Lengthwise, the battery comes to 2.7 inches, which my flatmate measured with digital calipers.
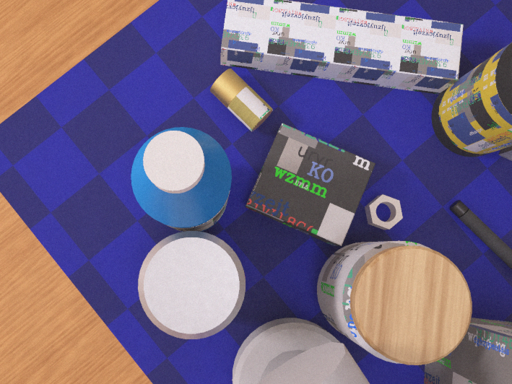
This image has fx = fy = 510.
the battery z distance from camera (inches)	21.6
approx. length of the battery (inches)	2.7
